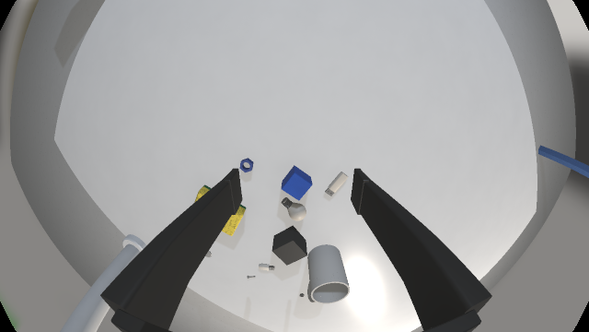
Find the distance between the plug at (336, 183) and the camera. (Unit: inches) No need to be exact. Approximately 13 inches
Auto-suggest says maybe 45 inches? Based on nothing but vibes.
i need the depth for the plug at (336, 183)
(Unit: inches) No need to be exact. Approximately 13 inches
